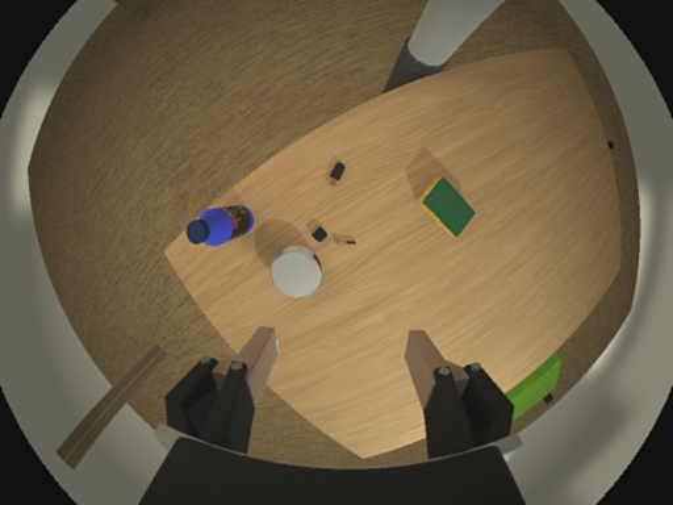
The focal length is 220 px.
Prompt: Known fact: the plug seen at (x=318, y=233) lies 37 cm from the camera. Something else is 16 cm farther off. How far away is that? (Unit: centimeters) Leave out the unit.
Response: 53

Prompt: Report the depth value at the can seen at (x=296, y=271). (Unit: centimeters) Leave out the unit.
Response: 36

